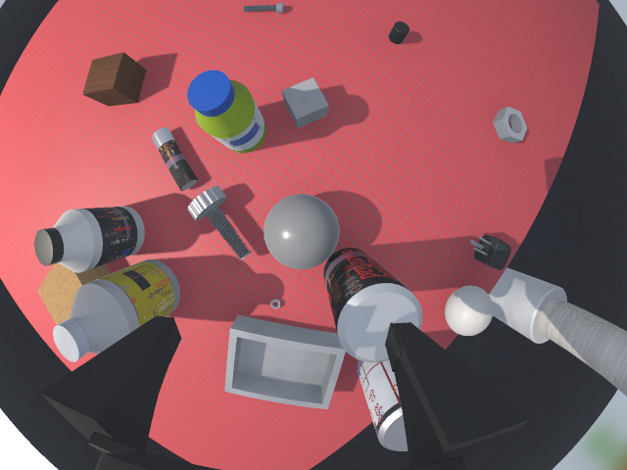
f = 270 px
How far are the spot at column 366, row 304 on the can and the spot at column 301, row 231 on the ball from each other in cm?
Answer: 8.4 centimeters.
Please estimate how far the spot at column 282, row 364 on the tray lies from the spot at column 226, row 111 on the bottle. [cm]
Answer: 26.5 centimeters.
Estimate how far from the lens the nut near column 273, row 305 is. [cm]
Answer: 28.1 centimeters.
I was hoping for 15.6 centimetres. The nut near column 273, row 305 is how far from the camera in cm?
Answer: 28.1 centimeters.
